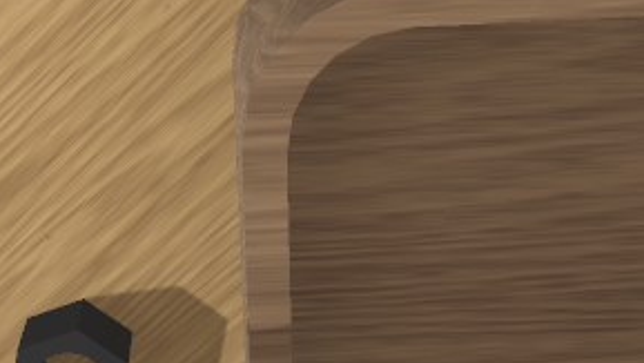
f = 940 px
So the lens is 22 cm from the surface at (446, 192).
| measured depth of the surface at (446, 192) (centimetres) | 22 |
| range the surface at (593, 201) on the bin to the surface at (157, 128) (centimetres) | 10 |
